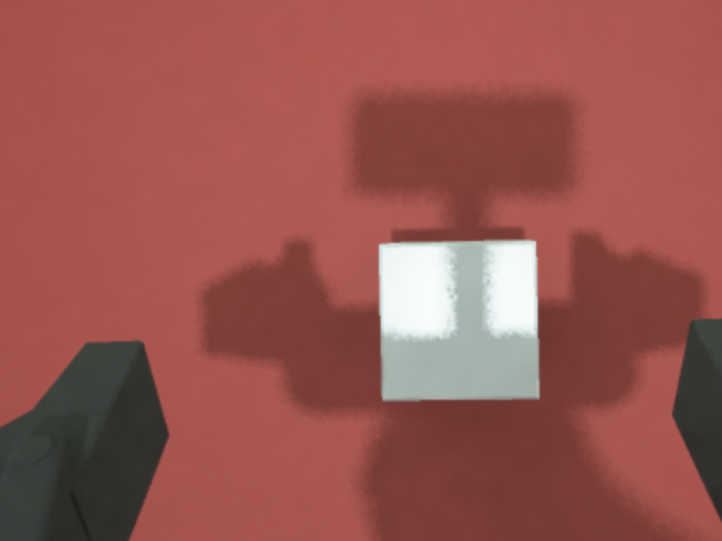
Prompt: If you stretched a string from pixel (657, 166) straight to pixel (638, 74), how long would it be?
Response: approx. 3.2 centimeters

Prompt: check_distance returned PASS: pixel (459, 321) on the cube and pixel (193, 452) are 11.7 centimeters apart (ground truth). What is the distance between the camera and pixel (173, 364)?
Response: approx. 26.6 centimeters

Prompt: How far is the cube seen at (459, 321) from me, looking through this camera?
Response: approx. 20.6 centimeters

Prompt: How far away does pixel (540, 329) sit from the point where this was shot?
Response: approx. 24.7 centimeters

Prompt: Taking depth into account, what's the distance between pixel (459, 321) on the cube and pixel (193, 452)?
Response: 11.7 centimeters

